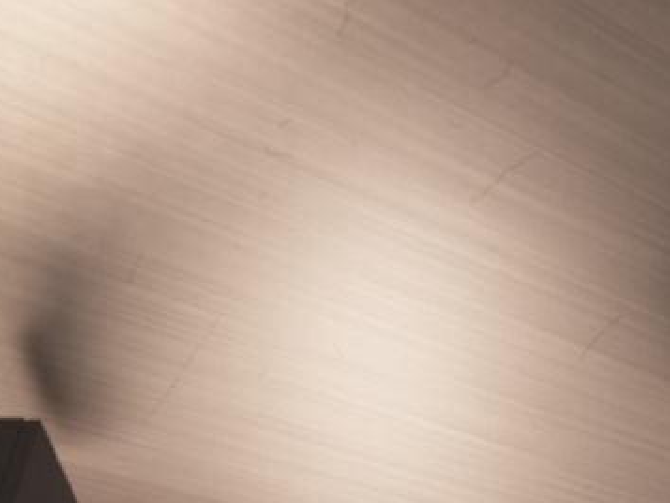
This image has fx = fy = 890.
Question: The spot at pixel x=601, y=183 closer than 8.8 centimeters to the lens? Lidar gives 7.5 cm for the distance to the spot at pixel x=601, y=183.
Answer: yes

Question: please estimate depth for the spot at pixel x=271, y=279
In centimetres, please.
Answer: 8.2 centimeters

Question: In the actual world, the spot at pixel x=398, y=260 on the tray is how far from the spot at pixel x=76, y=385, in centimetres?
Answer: 3.6 centimeters

